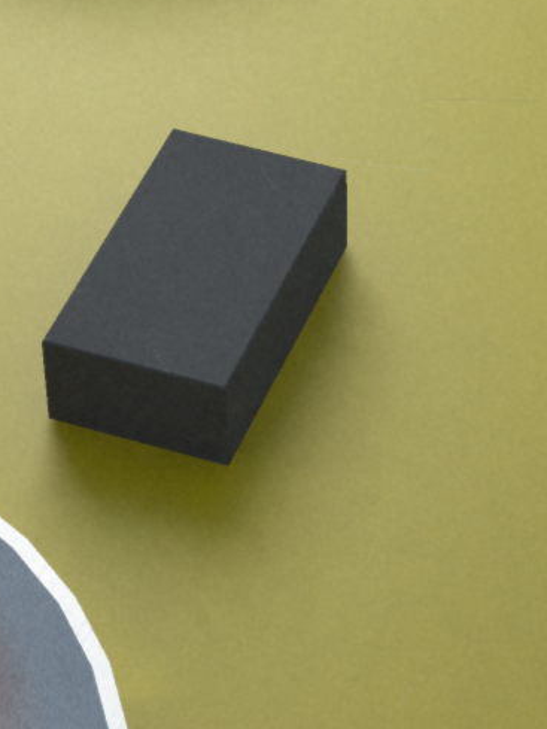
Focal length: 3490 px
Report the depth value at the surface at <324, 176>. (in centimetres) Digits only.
73.3
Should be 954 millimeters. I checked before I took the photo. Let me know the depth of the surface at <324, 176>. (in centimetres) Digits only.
95.4
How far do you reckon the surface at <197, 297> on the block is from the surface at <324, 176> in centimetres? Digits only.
5.8
